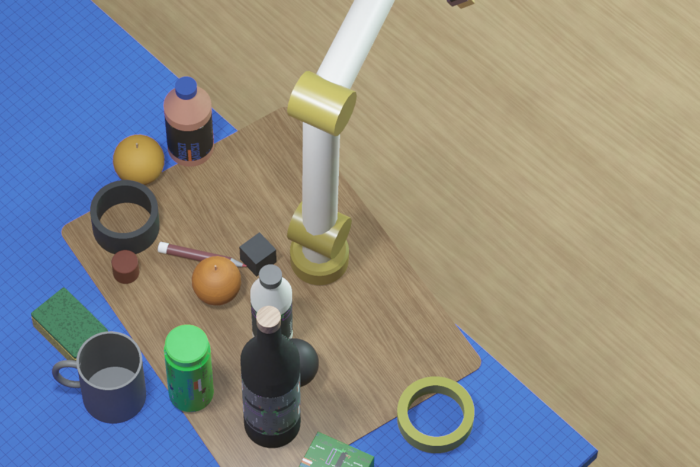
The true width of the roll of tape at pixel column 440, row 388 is 0.1 meters.
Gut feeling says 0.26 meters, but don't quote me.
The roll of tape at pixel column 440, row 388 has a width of 0.1 meters.
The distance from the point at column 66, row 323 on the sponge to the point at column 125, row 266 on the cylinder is 0.12 meters.
